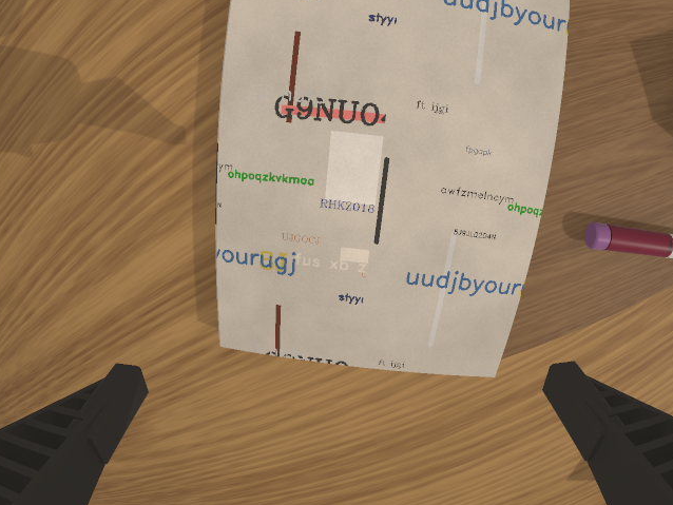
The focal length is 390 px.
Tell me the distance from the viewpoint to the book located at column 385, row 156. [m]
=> 0.161m
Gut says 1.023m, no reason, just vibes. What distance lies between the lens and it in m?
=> 0.161m
